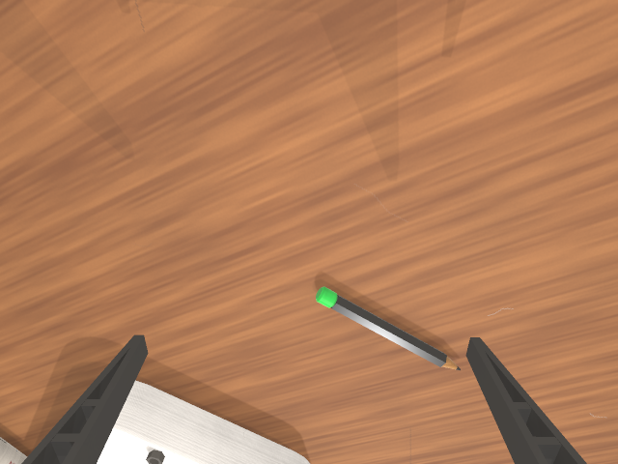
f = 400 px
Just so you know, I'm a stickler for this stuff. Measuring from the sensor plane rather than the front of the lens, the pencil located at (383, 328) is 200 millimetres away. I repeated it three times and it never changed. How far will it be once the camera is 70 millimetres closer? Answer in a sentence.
It works out to 130 millimetres.
